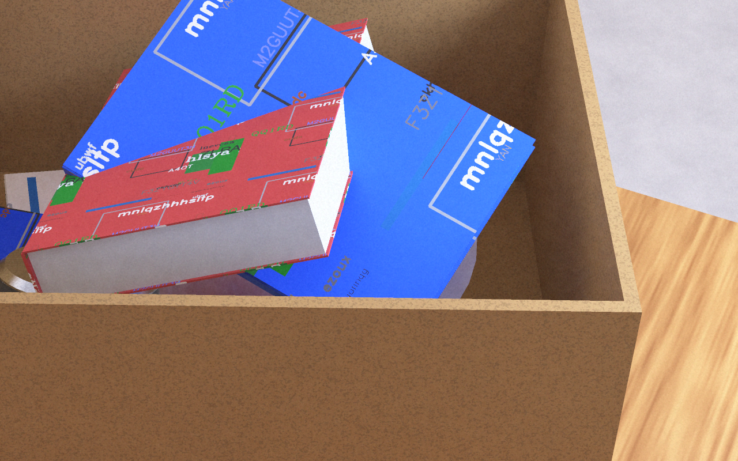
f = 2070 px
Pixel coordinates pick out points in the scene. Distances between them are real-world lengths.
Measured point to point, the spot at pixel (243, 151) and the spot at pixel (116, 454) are 164 mm apart.
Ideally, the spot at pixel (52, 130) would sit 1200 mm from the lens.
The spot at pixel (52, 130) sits 1252 mm from the camera.
